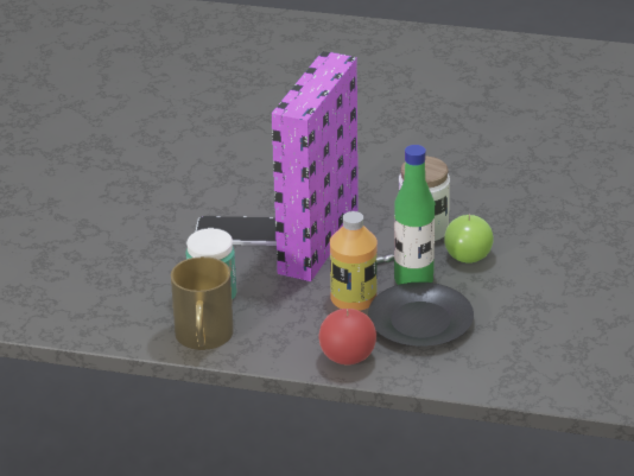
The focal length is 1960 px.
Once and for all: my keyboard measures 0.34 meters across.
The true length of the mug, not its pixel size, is 0.13 meters.
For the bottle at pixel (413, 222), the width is 0.06 meters.
